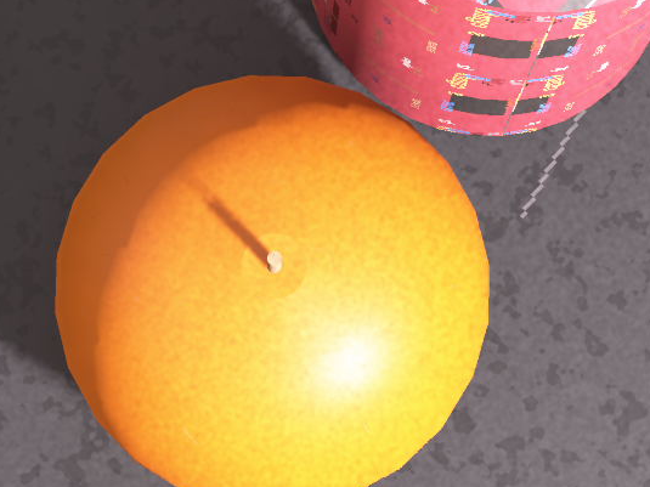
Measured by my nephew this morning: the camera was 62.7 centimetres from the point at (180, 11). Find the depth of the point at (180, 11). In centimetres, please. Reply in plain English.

You said it's 62.7 centimetres.

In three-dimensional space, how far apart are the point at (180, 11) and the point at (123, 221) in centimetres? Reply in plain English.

Straight line: 7.8 centimetres.

